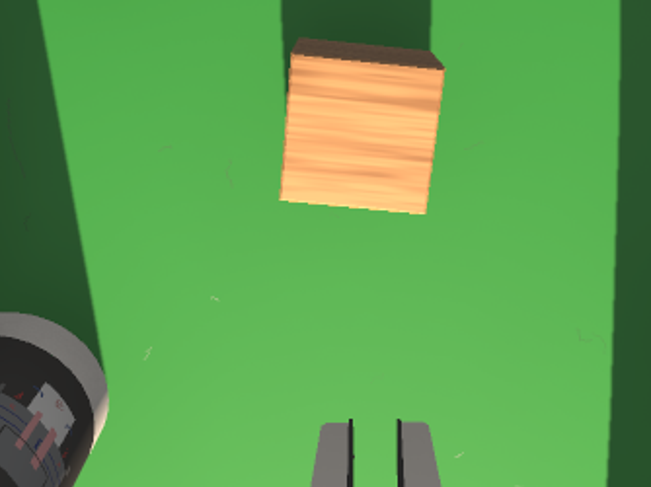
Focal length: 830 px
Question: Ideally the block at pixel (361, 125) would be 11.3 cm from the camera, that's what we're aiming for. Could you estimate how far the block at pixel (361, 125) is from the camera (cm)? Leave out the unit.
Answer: 19

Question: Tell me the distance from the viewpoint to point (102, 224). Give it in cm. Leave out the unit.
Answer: 23.6

